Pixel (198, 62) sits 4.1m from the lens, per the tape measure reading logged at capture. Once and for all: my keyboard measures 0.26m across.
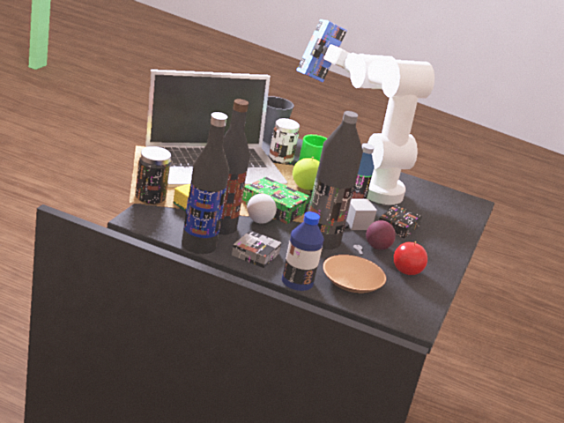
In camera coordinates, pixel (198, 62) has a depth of 4.1m.
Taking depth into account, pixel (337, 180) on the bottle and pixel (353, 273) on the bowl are 0.17m apart.
